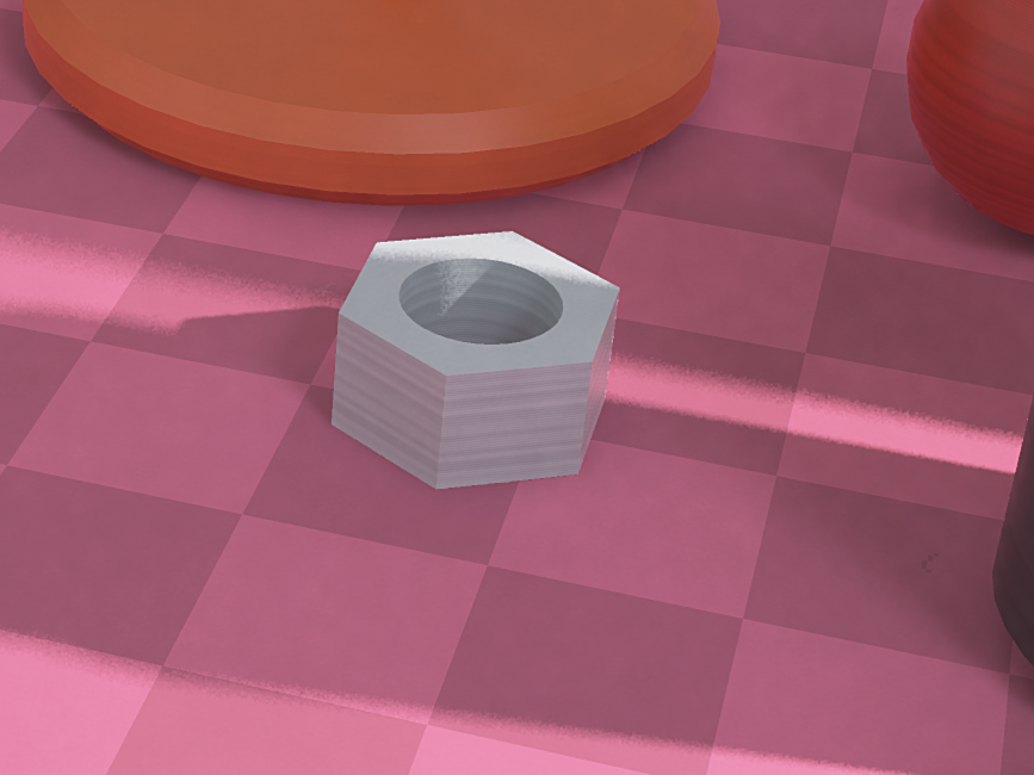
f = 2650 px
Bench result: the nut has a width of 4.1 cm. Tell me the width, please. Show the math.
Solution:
True span = 4.1 cm (given)
So the width is 4.1 cm.
